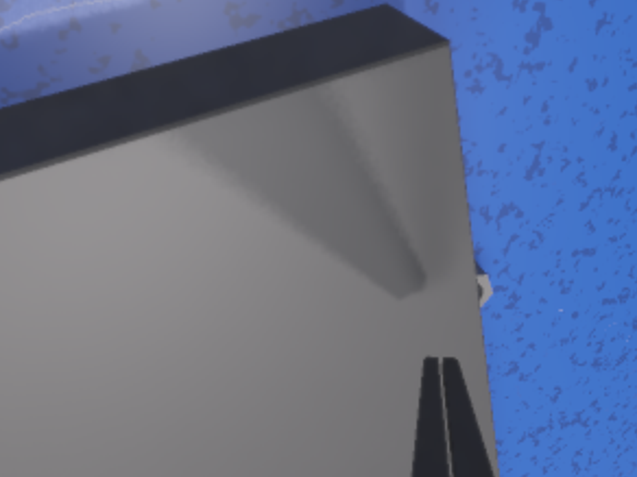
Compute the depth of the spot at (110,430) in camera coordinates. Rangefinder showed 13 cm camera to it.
13 cm
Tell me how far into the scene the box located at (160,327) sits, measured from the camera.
12 cm
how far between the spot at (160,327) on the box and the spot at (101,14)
6 cm
